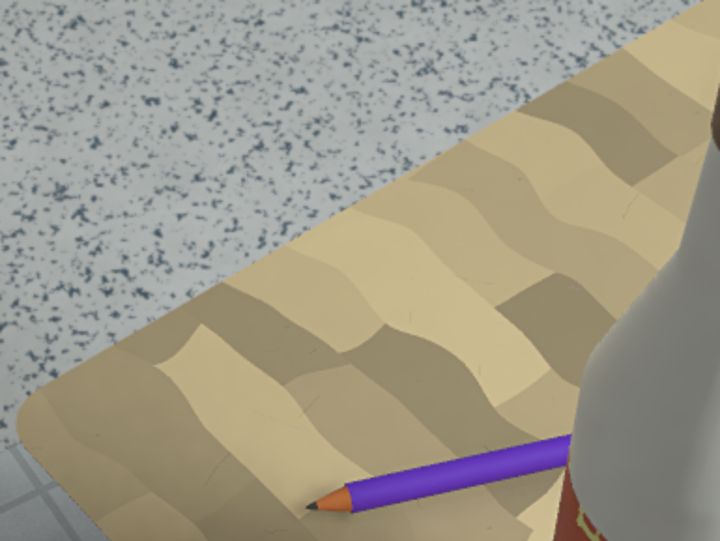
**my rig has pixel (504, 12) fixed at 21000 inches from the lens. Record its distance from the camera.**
I think there's been a mix-up: it looks like 77.7 inches, not 21000 inches.

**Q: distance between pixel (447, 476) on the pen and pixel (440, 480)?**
0.1 inches.

